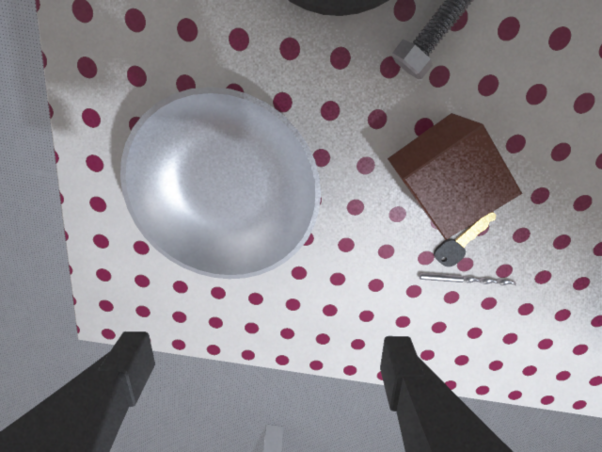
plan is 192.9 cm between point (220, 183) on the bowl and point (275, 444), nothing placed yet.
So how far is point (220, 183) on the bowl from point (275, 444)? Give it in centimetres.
147.6
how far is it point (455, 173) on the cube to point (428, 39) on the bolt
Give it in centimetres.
7
